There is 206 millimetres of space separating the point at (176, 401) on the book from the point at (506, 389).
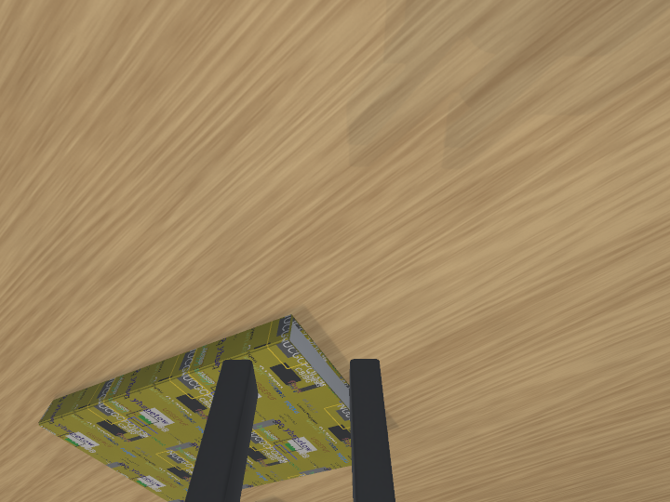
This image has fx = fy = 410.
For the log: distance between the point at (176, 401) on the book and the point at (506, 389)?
206 millimetres
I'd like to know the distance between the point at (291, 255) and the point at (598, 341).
roughly 179 millimetres
